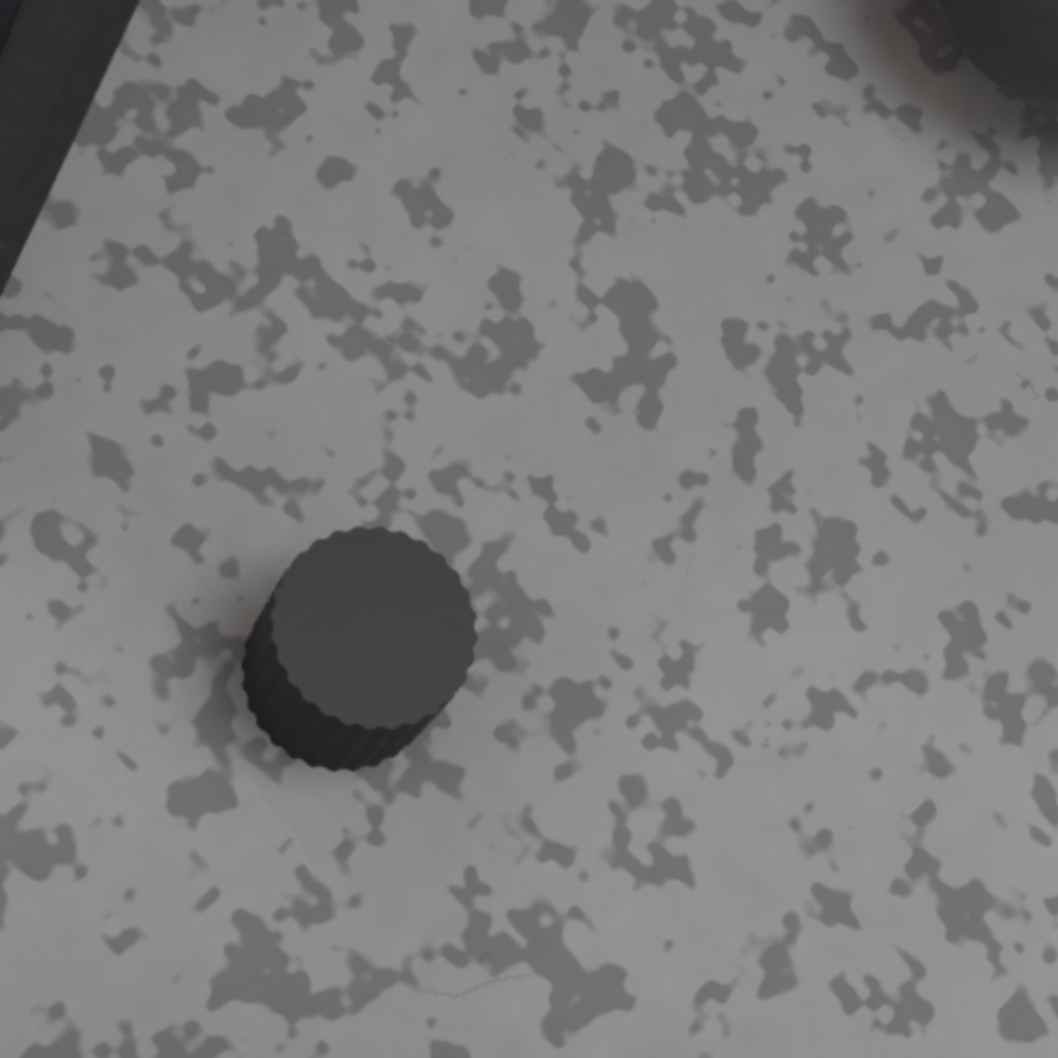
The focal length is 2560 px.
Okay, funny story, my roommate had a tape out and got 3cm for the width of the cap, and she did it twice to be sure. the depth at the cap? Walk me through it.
Physical span = 3.0 cm (given)
Opposite edges: (274, 587), (440, 711)
Apparent span = sqrt((440 - 274)**2 + (711 - 587)**2) = 207 px
Depth = focal length * physical span / apparent span = 2560 * 3.0 / 207 = 37.1 cm
